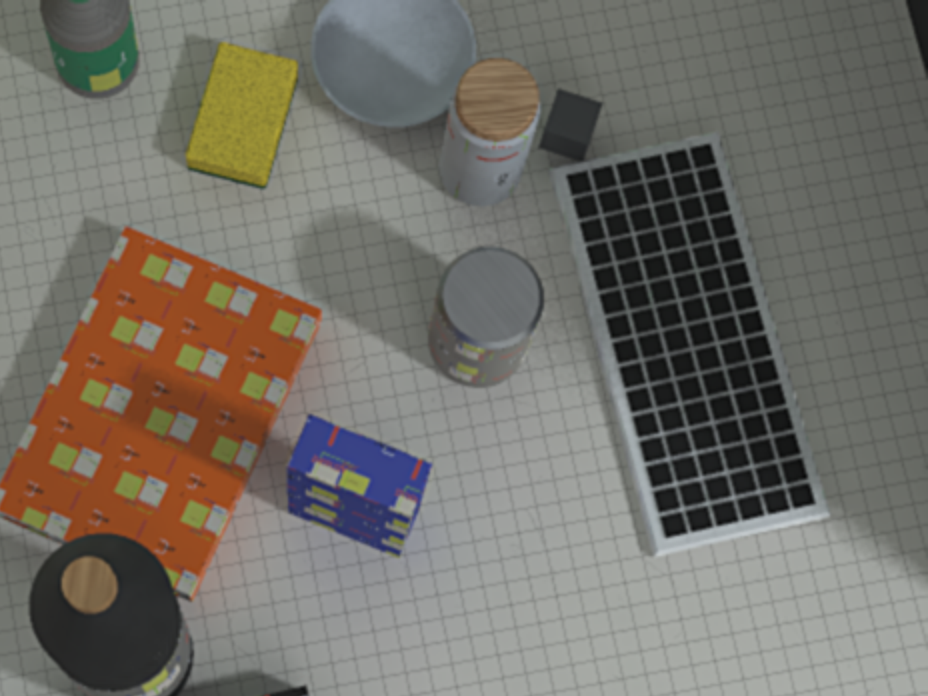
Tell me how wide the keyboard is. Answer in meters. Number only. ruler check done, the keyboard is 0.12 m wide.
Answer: 0.12
